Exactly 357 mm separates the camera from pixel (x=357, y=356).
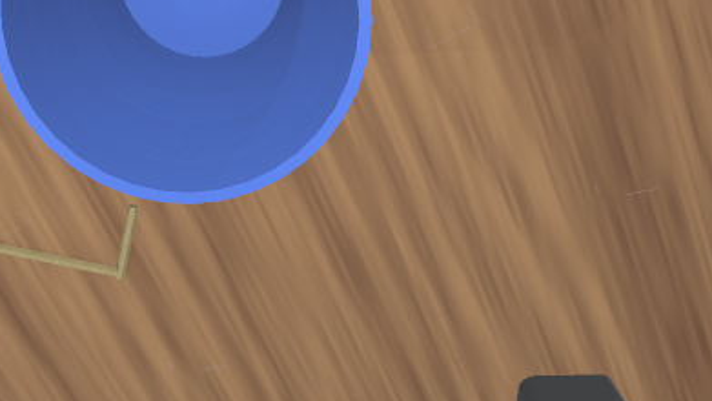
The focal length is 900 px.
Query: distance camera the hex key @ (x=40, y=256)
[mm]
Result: 324 mm
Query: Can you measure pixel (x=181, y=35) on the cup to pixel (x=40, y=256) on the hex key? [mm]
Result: 98 mm
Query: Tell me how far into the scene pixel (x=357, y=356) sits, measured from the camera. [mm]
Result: 357 mm
